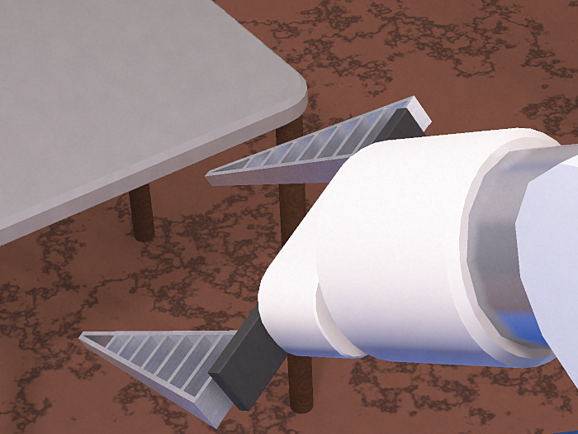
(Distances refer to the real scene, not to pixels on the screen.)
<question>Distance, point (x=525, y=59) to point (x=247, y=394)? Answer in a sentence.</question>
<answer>Taking depth into account, point (x=525, y=59) and point (x=247, y=394) are 1.955 meters apart.</answer>
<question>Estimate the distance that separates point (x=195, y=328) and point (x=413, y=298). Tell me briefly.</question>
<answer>The distance from point (x=195, y=328) to point (x=413, y=298) is 1.535 meters.</answer>
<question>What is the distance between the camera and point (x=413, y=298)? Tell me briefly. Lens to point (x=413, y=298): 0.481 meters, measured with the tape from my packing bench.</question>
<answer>In camera coordinates, point (x=413, y=298) has a depth of 0.481 meters.</answer>
